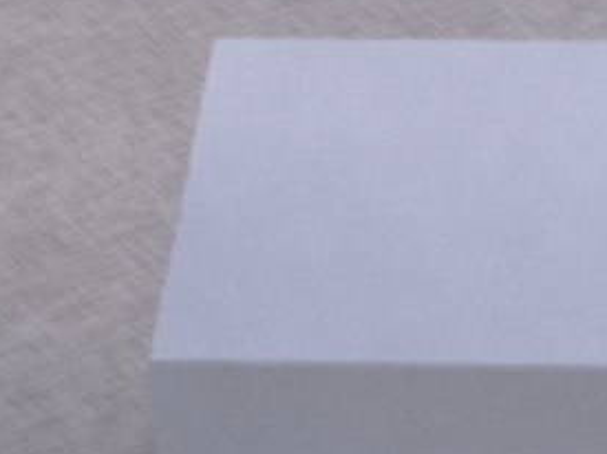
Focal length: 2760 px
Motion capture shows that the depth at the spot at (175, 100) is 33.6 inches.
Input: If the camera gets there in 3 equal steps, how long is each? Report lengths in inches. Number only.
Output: 11.2
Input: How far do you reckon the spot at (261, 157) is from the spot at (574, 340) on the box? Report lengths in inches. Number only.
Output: 4.2
